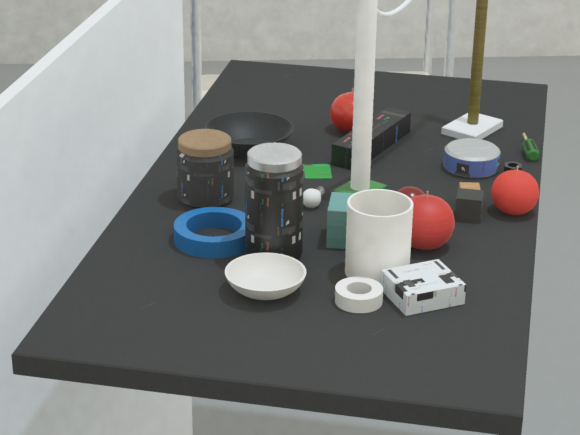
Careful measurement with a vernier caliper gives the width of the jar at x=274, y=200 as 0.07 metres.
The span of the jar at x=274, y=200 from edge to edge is 0.07 metres.
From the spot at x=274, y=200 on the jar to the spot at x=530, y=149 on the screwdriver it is 0.52 metres.
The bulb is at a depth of 1.78 metres.
